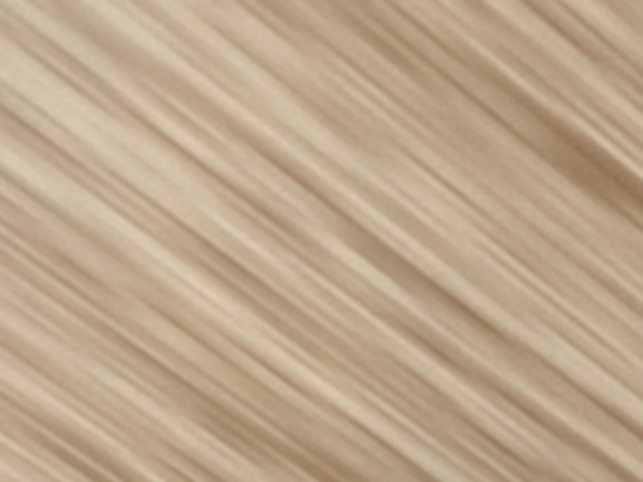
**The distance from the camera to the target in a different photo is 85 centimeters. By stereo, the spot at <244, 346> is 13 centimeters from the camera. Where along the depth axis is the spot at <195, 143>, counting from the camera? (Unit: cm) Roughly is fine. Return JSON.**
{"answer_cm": 12}

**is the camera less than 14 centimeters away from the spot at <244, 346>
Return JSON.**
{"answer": true}

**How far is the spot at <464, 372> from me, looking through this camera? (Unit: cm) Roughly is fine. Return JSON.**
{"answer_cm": 13}

